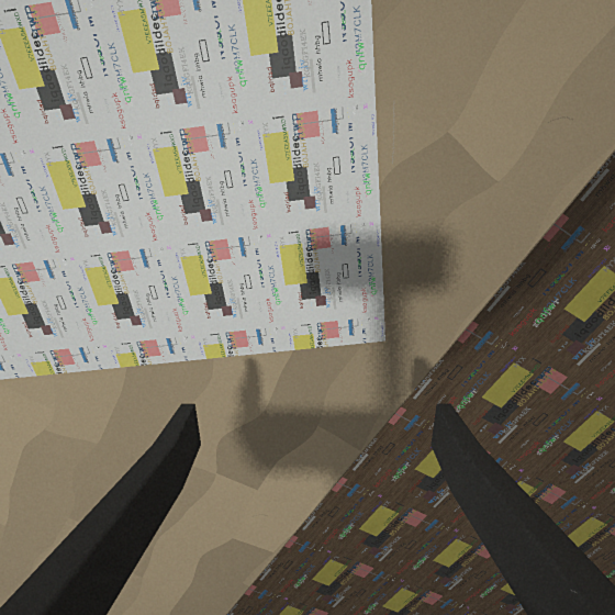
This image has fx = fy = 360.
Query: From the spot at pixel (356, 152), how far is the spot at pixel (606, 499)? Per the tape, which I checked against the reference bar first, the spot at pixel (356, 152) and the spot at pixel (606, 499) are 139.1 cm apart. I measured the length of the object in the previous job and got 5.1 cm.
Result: 139.1 cm
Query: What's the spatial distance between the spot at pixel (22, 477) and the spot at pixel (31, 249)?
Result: approx. 14.2 cm
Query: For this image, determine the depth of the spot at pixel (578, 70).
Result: approx. 13.3 cm
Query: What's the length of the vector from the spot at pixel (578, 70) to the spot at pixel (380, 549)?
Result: approx. 133.1 cm
